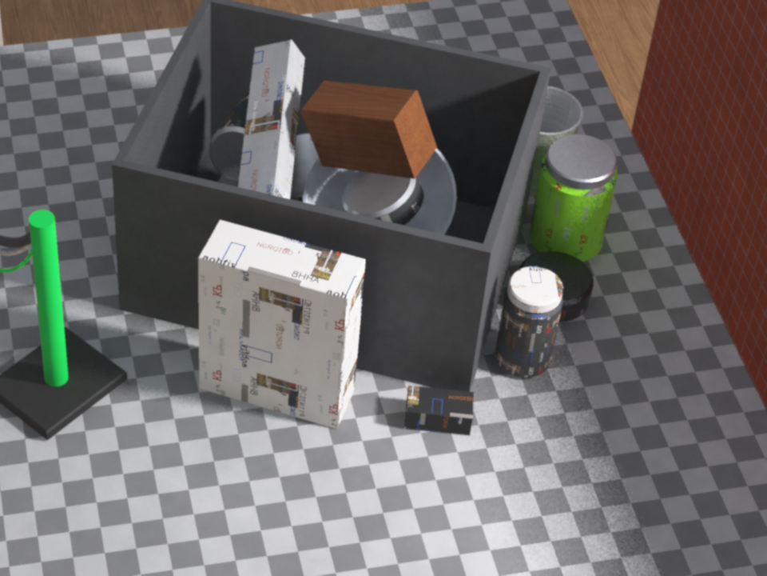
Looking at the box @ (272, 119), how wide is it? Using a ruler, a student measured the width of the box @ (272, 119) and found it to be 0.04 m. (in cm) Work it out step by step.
Physical size ≈ 4.0 cm (as stated)
No estimate is needed, so the answer is 4.0 cm.
